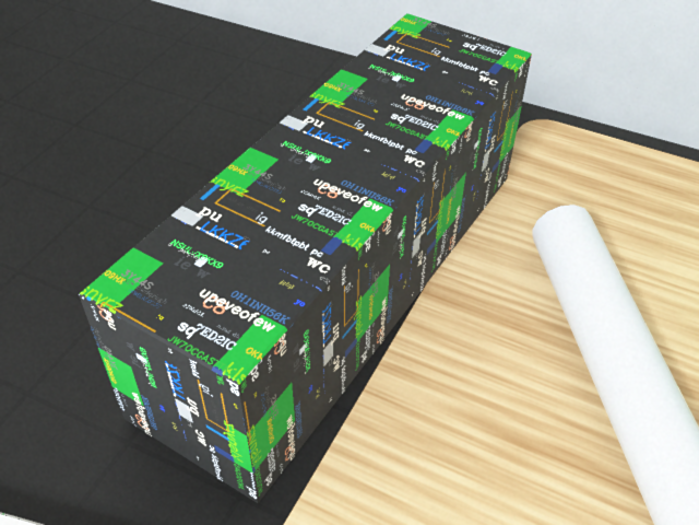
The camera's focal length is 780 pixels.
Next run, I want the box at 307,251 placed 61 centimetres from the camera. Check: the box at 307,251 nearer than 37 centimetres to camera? yes
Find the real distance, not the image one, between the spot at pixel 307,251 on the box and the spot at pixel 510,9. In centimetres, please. 54.2
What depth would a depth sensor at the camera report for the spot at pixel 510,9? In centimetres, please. 70.6
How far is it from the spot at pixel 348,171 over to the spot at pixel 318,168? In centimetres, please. 1
